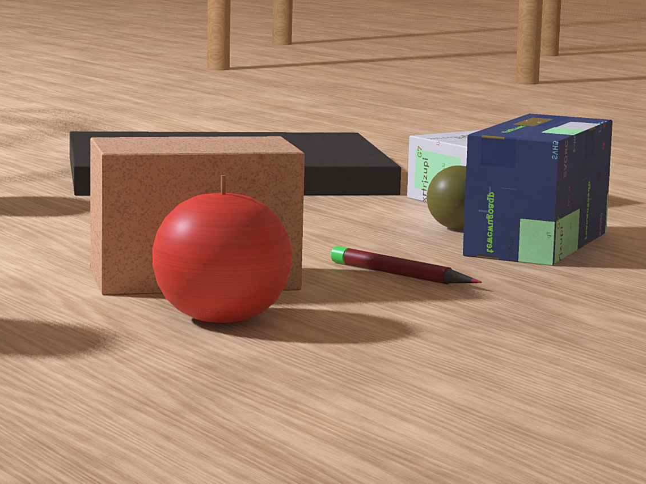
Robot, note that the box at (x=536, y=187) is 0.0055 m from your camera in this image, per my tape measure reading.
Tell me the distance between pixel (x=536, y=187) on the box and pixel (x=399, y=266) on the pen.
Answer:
Close to 0.107 m.
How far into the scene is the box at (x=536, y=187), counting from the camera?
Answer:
That 0.0055 m doesn't fit this picture. I'd estimate 1.141 m.
